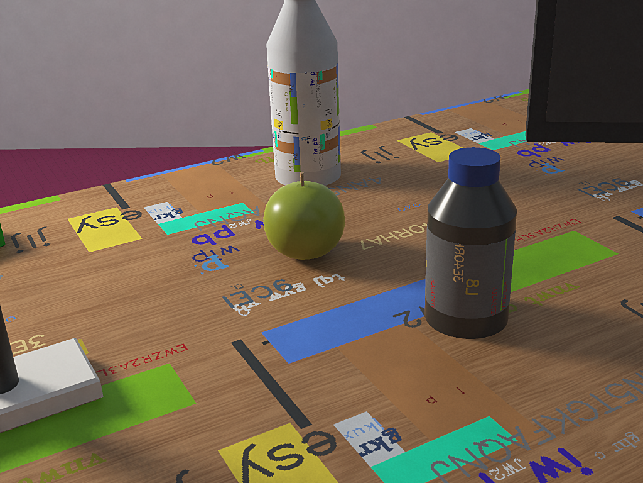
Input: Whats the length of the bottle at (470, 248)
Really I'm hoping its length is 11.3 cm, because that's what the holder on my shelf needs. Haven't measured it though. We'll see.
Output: ~11.8 cm
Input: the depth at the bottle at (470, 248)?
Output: ~48.2 cm
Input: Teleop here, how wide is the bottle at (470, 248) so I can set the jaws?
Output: ~5.2 cm
